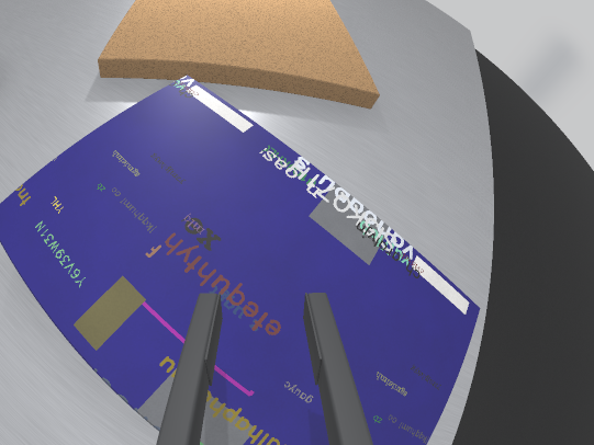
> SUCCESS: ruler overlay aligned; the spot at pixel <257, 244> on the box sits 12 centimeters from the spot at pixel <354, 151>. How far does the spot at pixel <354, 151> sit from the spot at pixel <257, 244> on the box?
12 centimeters, as you mentioned.
